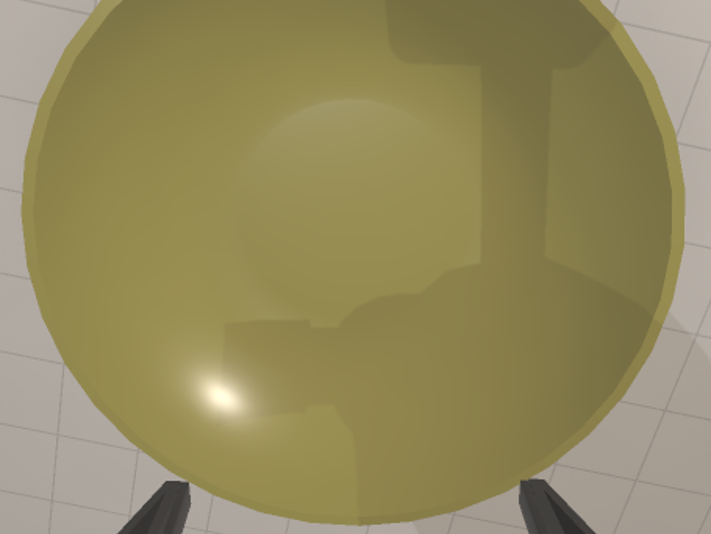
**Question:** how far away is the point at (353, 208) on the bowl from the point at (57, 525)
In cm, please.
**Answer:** 15.7 centimeters

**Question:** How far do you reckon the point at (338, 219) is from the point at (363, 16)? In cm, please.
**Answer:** 5.7 centimeters

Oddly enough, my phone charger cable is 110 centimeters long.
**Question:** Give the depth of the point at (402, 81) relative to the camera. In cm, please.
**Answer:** 21.2 centimeters

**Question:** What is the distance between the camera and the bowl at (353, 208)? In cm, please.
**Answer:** 22.5 centimeters

